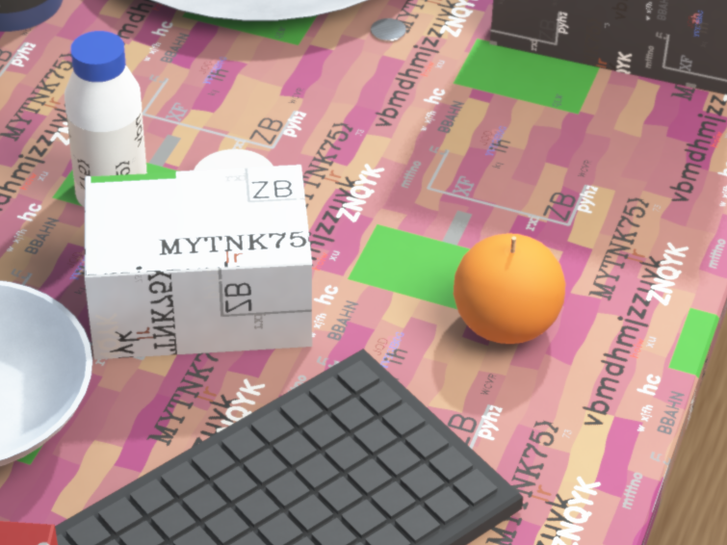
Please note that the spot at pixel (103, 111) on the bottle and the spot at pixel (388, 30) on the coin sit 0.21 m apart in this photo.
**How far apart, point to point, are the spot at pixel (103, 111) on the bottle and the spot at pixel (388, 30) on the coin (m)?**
0.21 m

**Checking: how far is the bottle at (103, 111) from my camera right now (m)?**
0.941 m

